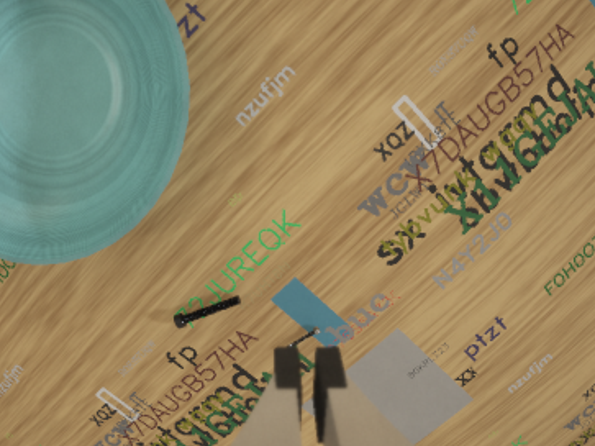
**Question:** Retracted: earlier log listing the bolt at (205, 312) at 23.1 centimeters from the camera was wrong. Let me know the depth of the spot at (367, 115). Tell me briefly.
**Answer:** That's 27.8 centimeters.

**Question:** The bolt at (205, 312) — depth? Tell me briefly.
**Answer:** The depth is 30.3 centimeters.

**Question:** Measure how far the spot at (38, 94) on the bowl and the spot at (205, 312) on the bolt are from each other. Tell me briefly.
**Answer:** Looks like 16.4 centimeters.

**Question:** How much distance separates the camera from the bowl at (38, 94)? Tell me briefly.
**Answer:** I'd say 25.6 centimeters.

